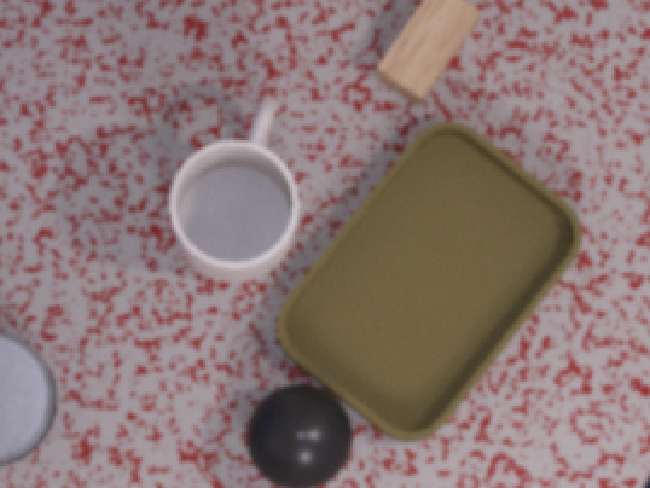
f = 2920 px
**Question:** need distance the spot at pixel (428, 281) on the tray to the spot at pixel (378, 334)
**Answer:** 0.05 meters

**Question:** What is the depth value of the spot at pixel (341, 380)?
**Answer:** 1.84 meters

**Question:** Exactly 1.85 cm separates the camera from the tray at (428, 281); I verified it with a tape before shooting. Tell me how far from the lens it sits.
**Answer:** It looks closer to 1.85 meters, so I'd double-check that 1.85 cm.

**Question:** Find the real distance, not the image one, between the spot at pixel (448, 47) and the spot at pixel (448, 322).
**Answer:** 0.17 meters

